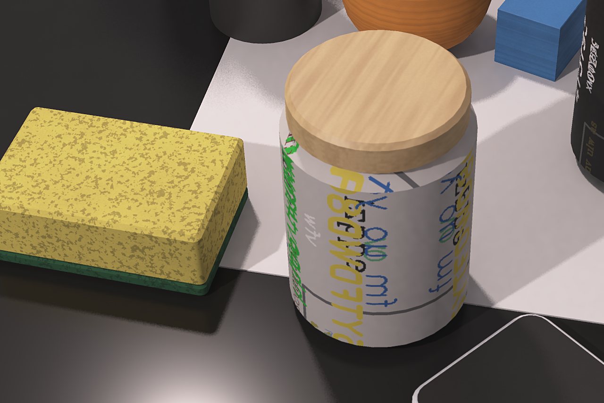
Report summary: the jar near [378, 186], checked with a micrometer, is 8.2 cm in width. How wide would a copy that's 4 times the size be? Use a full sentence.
Going by the figure you gave, it's 32.8 cm.
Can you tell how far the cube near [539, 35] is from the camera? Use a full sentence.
Seen from the camera, the cube near [539, 35] lies at a depth of 77.2 cm.
